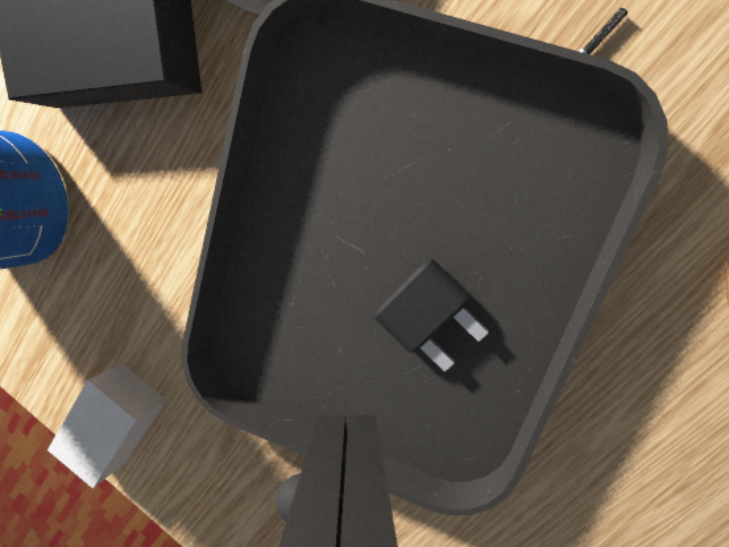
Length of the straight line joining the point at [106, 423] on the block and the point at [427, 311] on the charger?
18.9 centimetres

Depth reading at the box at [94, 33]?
21.4 centimetres

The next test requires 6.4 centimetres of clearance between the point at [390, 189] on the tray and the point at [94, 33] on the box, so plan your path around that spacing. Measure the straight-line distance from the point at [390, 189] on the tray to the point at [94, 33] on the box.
14.8 centimetres

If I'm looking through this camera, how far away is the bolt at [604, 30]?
18.2 centimetres

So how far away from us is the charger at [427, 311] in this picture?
20.9 centimetres

